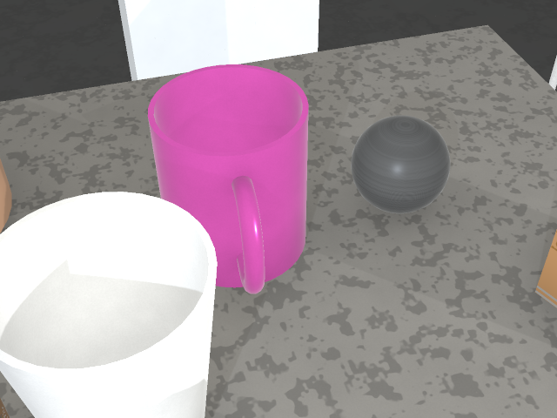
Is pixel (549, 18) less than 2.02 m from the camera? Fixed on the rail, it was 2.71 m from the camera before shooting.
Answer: No.
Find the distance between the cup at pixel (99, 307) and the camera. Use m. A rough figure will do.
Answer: 0.44
